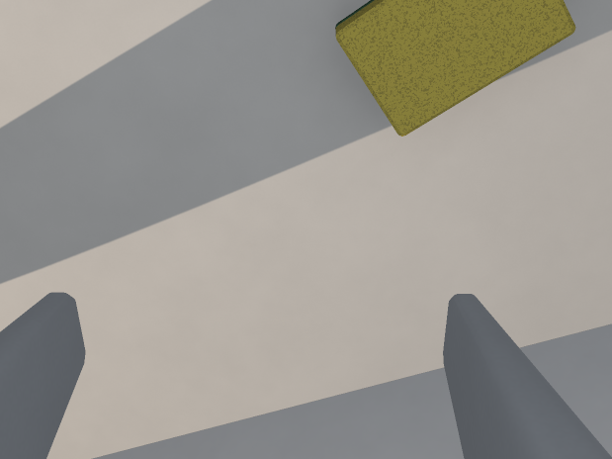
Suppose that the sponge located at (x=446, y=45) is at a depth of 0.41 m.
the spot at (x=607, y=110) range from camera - 0.46 m
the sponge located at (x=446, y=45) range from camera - 0.41 m
